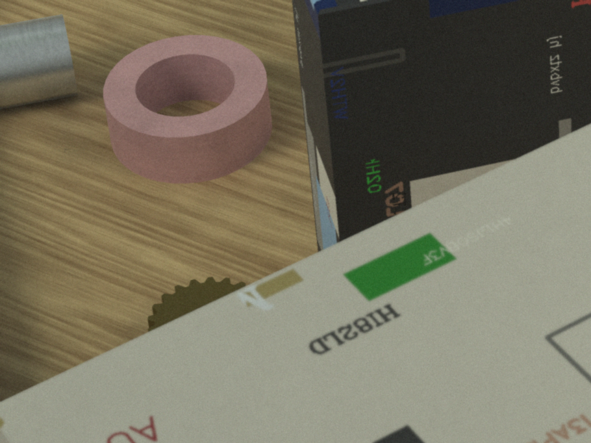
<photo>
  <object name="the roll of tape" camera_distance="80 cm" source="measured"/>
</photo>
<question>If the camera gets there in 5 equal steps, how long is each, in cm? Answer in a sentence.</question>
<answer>That would be 16 cm.</answer>
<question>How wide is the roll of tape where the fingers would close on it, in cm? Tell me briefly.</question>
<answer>5.1 cm wide.</answer>
